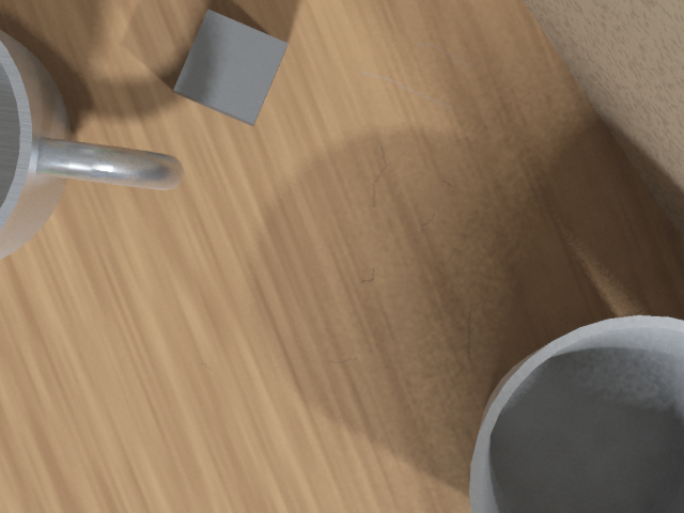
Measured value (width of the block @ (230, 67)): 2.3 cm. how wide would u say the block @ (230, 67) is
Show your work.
Actual size = 2.3 cm (as stated)
So the width is 2.3 cm.
